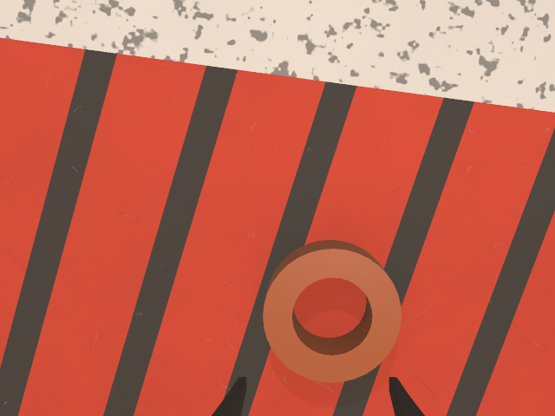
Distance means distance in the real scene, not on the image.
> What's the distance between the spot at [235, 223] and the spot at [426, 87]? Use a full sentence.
Measured in 3D, the distance from the spot at [235, 223] to the spot at [426, 87] is 9.8cm.
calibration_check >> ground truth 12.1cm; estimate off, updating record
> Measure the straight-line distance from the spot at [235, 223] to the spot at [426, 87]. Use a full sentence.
Going straight from the spot at [235, 223] to the spot at [426, 87] covers 12.1cm.
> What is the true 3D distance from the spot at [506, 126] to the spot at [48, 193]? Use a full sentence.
The segment joining the spot at [506, 126] and the spot at [48, 193] has a length of 24cm.
